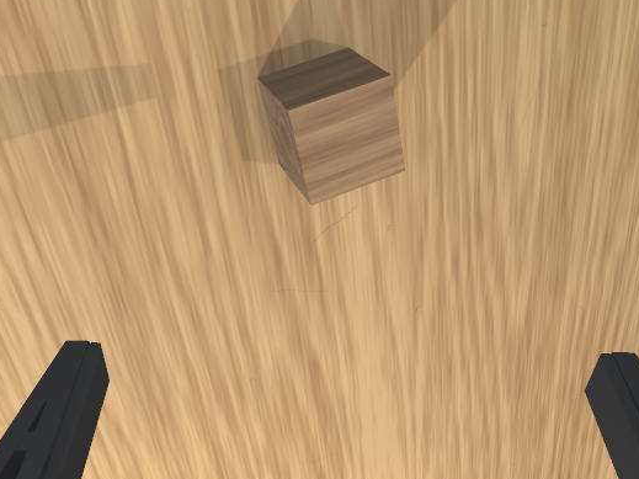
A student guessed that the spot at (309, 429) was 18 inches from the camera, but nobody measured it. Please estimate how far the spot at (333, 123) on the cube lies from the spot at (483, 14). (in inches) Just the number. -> 3.3
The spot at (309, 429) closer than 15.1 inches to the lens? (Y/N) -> Y
